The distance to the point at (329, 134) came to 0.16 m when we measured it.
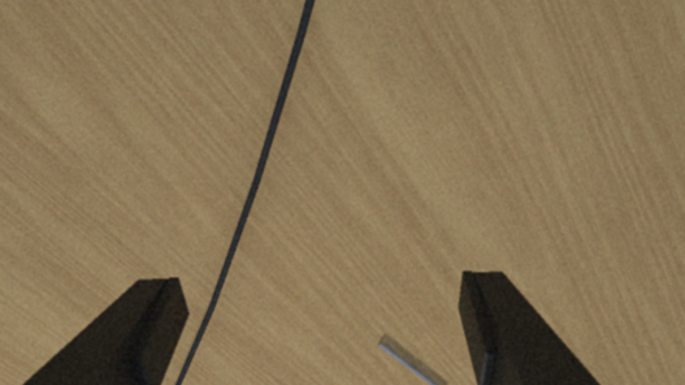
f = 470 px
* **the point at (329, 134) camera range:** 0.16 m
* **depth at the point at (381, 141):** 0.161 m
